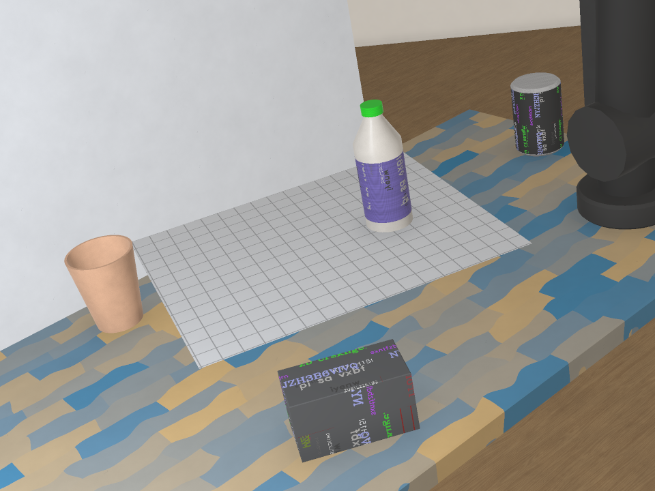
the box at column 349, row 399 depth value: 987 millimetres
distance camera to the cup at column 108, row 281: 1243 millimetres
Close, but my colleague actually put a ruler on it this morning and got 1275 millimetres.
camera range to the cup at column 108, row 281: 1275 millimetres
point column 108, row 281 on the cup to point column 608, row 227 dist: 662 millimetres
